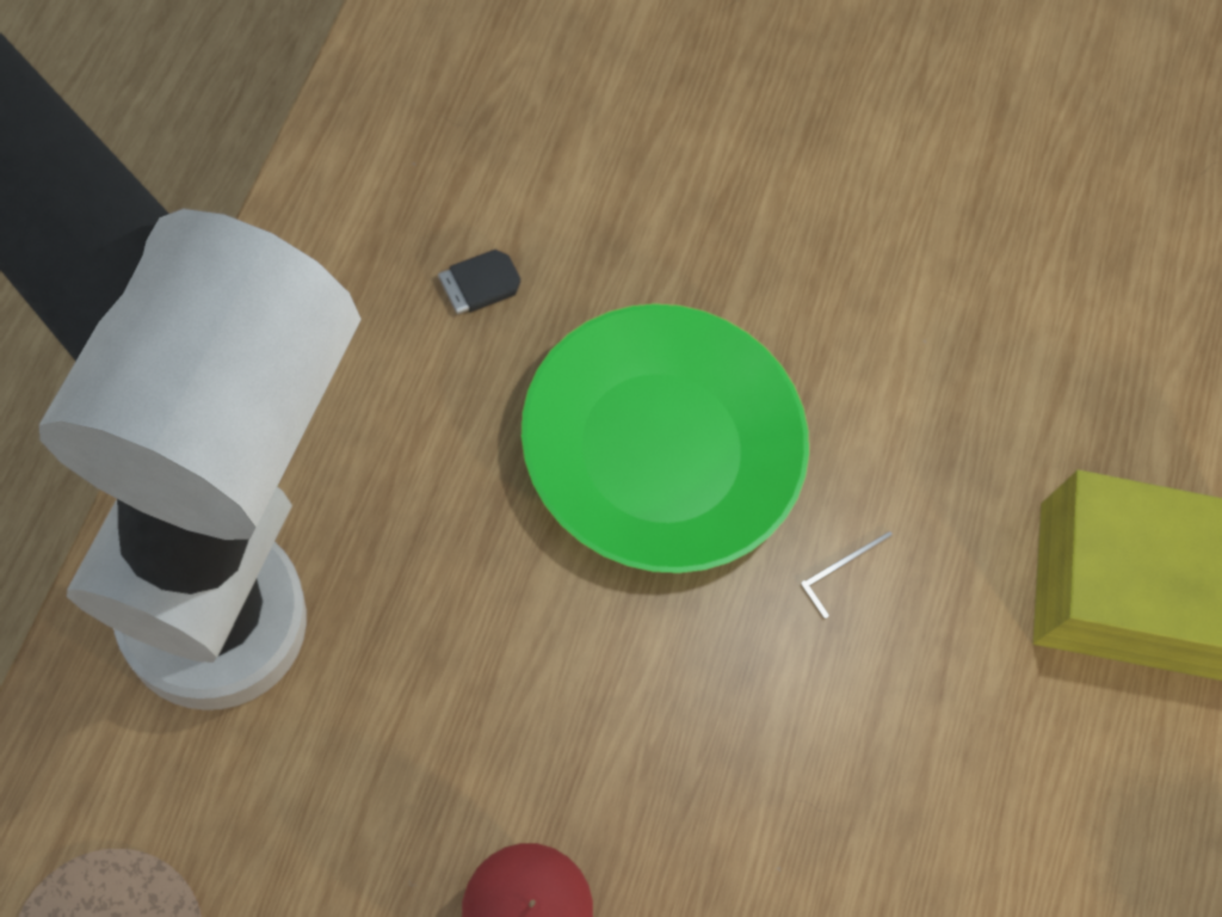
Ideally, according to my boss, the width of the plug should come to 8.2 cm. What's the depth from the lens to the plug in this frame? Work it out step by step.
Actual span ≈ 3.2 cm
Opposite edges: (472, 258), (490, 305)
Span in pixels = sqrt((490 - 472)^2 + (305 - 258)^2) = 50 px
Focal length ≈ 1540 px
Distance = focal length * actual span / span in pixels = 1540 * 3.2 / 50 = 98.6 cm
